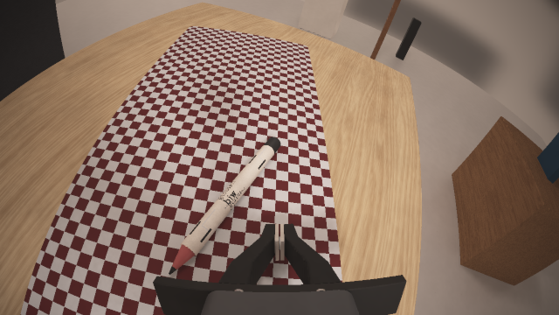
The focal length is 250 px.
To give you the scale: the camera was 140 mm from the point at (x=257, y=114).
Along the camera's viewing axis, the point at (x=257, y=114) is 140 mm out.
